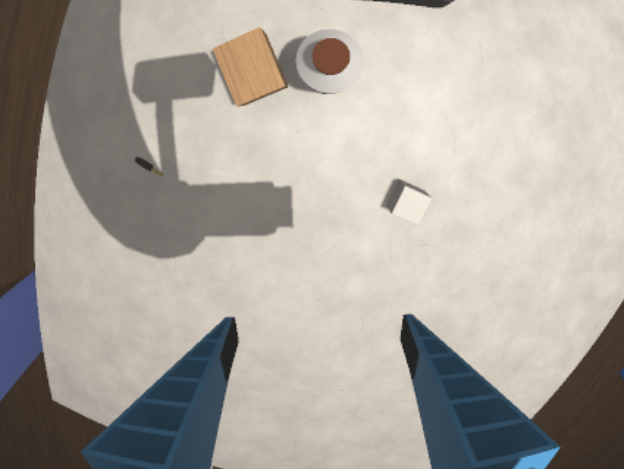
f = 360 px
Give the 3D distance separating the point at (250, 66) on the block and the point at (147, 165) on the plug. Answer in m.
0.181
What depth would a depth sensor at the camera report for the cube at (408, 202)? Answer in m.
0.392
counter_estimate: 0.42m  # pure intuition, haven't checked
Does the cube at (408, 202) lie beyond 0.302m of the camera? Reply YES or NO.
YES.
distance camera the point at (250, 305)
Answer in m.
0.489
